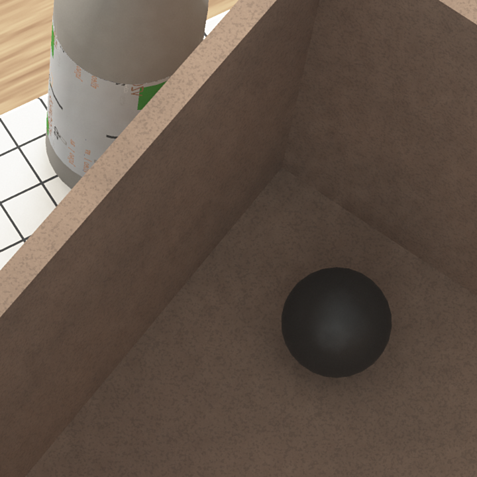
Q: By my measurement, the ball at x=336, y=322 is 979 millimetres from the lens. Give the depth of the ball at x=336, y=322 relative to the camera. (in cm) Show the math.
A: Depth = 97.9 cm, as given
So the depth is 97.9 cm.
